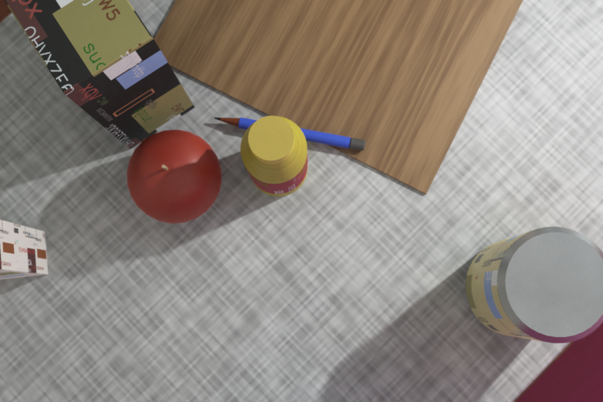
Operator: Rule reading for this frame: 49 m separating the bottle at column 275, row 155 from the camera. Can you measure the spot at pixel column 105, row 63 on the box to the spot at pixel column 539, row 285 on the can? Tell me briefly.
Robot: Estimated: 29.9 centimeters.
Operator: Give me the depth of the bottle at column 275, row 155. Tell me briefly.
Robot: 49 m can't be right. It looks like about 49 centimeters.
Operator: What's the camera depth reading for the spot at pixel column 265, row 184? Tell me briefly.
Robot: Roughly 54.3 centimeters from the viewpoint.
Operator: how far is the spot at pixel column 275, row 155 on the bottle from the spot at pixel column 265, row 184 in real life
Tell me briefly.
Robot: Looks like 5.7 centimeters.
